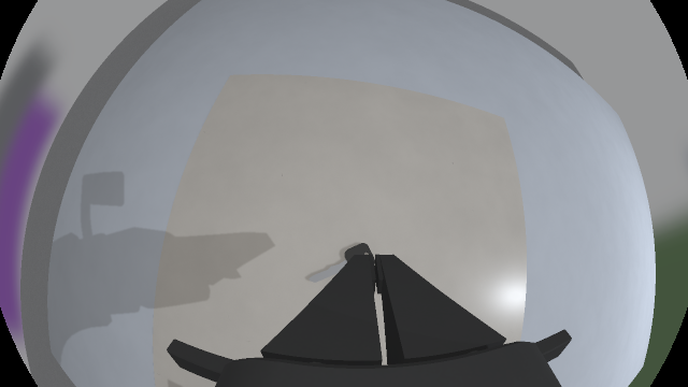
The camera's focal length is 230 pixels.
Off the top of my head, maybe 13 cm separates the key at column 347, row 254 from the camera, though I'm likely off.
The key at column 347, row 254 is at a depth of 16 cm.
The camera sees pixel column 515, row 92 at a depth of 25 cm.
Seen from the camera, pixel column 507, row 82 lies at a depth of 26 cm.
